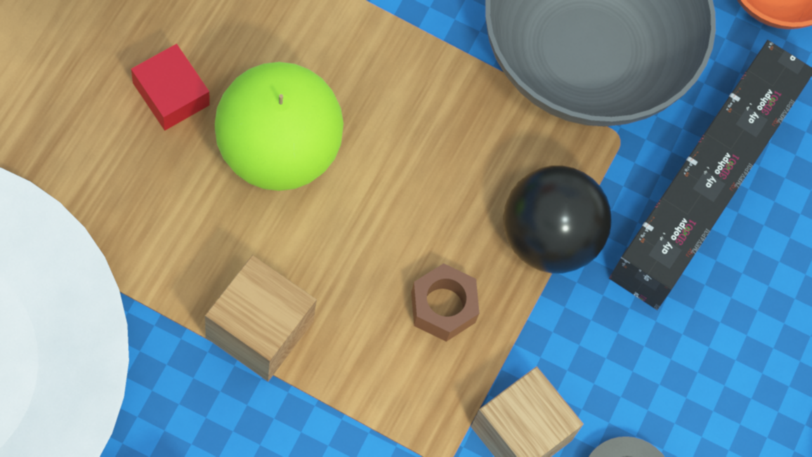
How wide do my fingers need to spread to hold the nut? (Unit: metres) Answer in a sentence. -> The width of the nut is 0.04 meters.
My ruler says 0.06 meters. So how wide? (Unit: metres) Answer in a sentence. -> In reality, the nut is 0.06 meters wide.
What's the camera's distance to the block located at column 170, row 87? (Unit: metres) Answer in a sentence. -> The block located at column 170, row 87 is at a depth of 1.66 meters.
